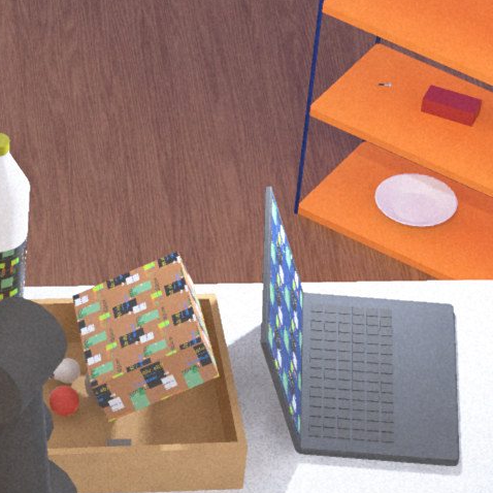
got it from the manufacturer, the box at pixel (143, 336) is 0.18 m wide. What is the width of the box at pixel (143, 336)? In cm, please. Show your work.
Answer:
True size = 18.0 cm, as given
So the width is 18.0 cm.
